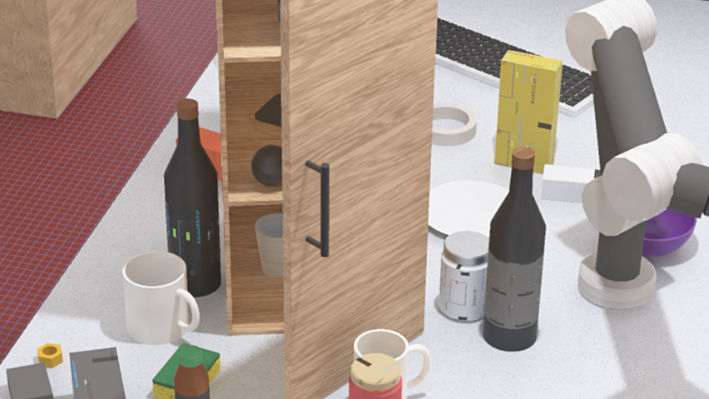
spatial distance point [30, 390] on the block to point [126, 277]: 0.2 metres
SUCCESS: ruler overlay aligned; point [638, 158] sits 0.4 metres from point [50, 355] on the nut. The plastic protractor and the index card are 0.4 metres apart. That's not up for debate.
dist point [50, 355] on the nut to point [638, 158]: 0.4 metres
